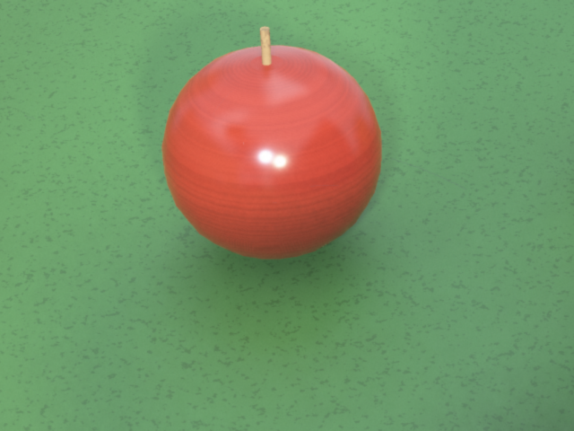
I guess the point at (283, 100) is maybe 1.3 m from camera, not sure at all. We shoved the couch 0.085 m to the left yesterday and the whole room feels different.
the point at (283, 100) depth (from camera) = 0.5 m.
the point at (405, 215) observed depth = 0.55 m.
